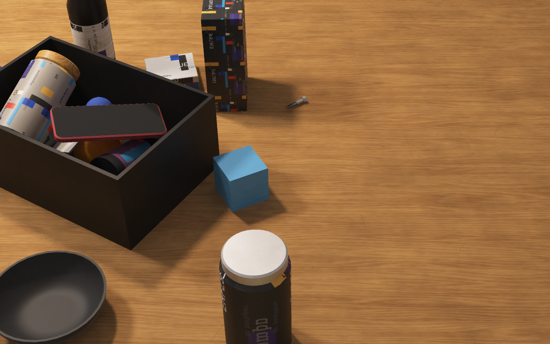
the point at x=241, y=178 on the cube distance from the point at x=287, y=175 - 11 cm
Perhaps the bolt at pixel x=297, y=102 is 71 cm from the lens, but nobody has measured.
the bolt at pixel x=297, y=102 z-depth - 129 cm
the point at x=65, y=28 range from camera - 149 cm
